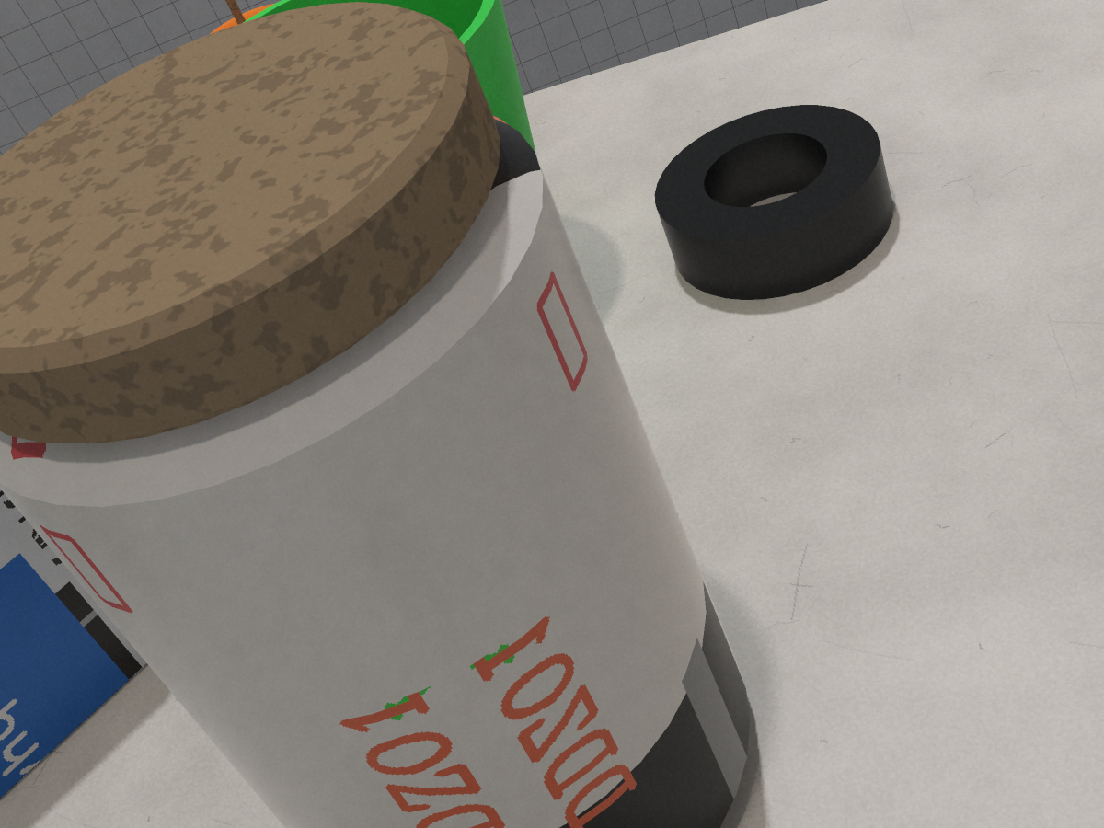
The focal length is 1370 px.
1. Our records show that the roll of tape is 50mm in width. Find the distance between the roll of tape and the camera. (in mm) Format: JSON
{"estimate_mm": 292}
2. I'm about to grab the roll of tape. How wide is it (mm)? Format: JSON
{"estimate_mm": 50}
